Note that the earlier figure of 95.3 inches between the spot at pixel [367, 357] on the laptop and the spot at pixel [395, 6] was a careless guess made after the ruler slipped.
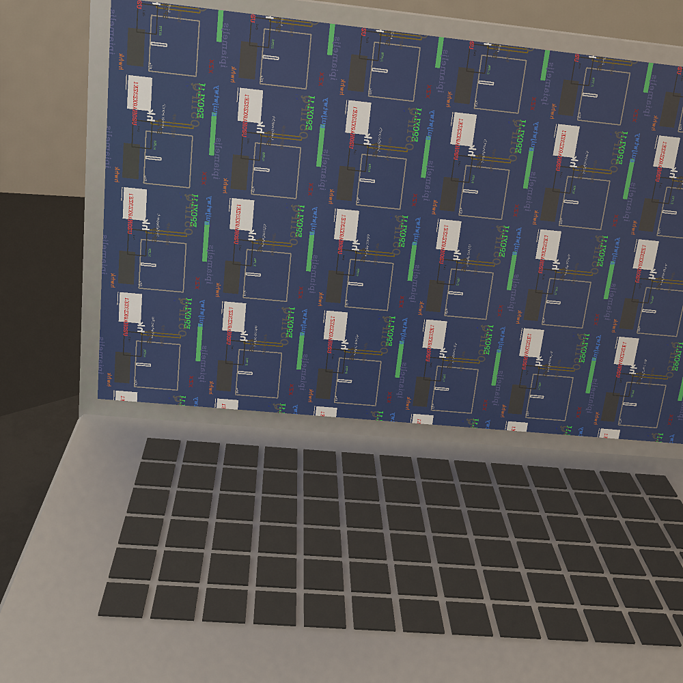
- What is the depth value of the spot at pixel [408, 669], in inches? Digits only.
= 11.8
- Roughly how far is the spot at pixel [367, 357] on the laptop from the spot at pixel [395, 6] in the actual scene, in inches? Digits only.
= 109.5
